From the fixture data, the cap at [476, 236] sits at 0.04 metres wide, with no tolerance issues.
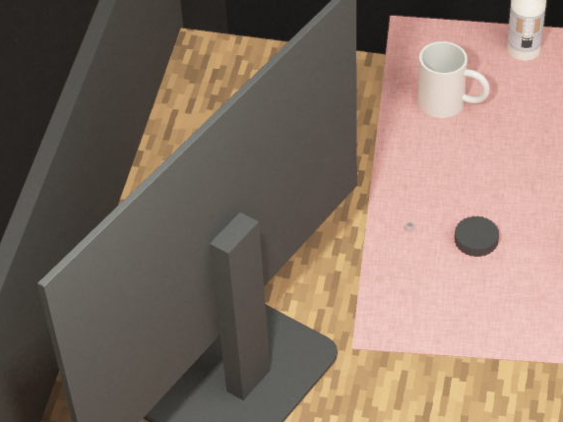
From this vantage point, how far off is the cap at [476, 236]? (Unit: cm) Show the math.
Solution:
True size = 4.0 cm (from the question)
Opposite edges: (455, 236), (498, 236)
Size in the image = 498 - 455 = 43 px
Focal length ~ 1620 px
Depth = focal length * true size / size in the image = 1620 * 4.0 / 43 = 150.7 cm
